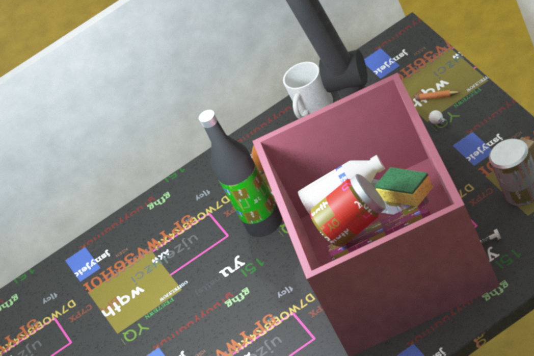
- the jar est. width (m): 0.09
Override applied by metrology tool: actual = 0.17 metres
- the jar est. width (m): 0.17
